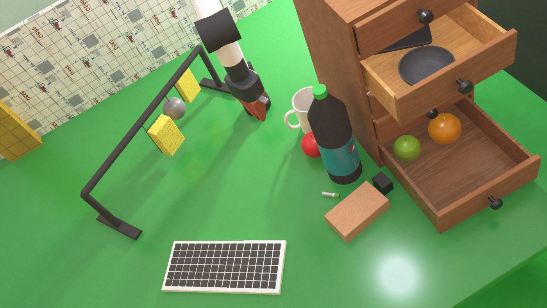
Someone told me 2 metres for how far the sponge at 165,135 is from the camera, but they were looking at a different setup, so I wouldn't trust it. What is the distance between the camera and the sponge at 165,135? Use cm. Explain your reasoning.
Actual span ≈ 7.6 cm
Opposite edges: (154, 143), (176, 126)
Span in pixels = √((176 − 154)² + (143 − 126)²) = 28 px
Focal length ≈ 510 px
Distance = focal length × actual span ÷ span in pixels = 510 × 7.6 ÷ 28 = 138.4 cm
